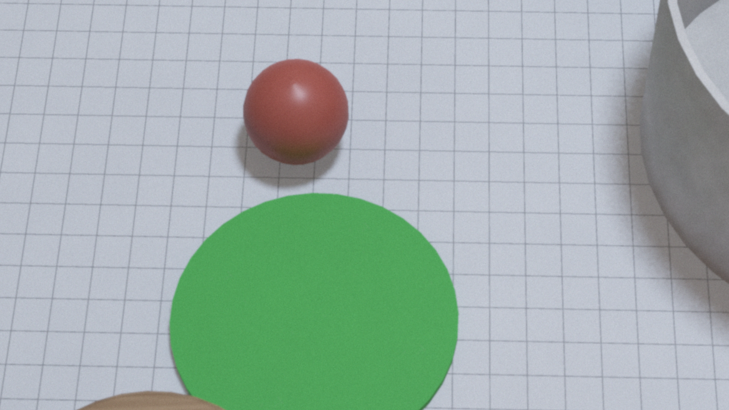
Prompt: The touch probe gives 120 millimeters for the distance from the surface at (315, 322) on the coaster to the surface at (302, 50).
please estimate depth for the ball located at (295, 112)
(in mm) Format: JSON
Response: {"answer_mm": 599}

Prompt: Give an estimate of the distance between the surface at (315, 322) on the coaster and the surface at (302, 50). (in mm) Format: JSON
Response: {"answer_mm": 120}

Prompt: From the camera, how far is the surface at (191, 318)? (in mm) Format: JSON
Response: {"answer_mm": 595}

